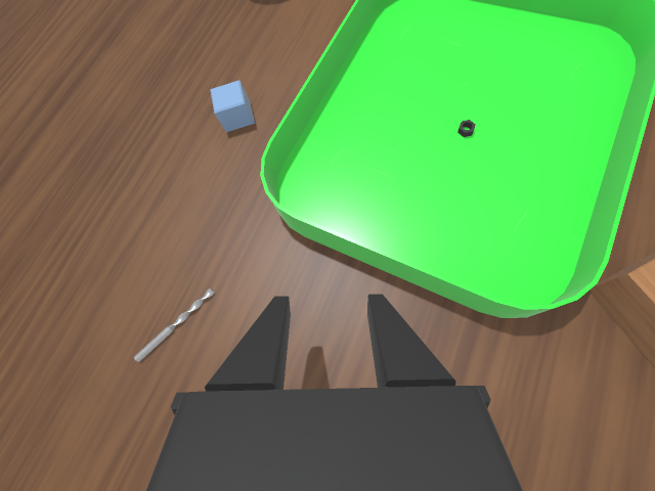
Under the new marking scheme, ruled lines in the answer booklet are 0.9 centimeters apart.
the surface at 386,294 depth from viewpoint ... 20.7 centimeters
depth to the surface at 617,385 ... 17.6 centimeters
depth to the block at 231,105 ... 24.4 centimeters
